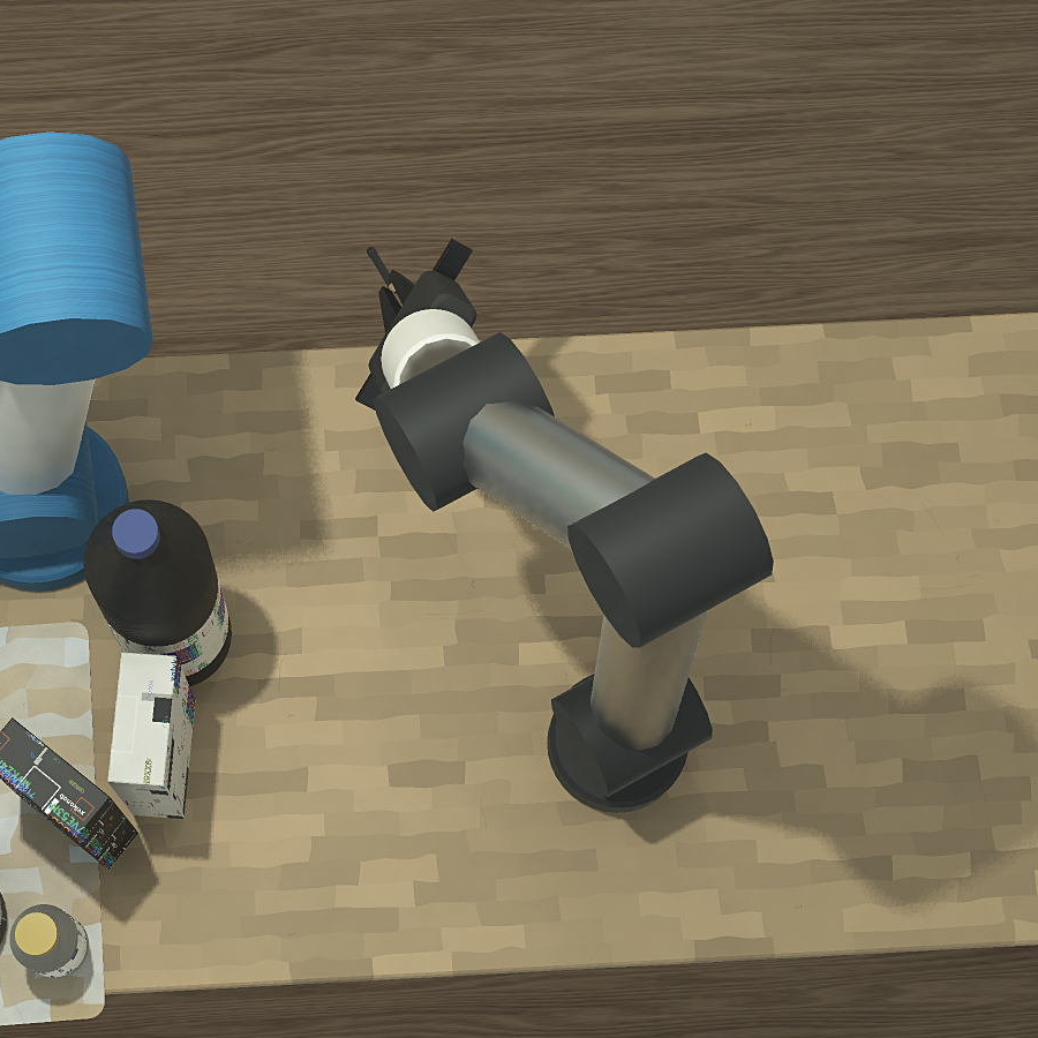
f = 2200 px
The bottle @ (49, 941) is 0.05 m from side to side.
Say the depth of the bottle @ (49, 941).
That's 1.69 m.

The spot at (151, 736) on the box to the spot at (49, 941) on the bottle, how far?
It comes to 0.18 m.

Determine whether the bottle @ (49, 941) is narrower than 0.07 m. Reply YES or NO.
YES

